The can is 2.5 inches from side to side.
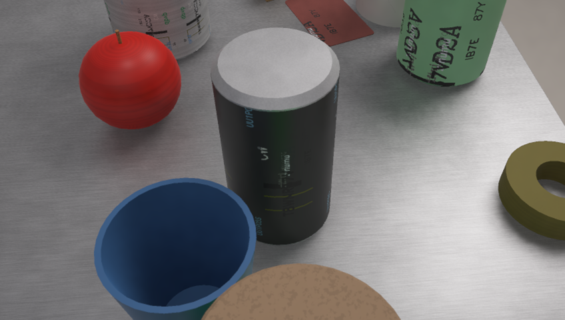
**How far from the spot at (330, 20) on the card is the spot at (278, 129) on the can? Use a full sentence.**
The straight-line distance between the spot at (278, 129) on the can and the spot at (330, 20) on the card is 11.2 inches.

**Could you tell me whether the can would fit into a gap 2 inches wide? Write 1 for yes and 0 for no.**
0

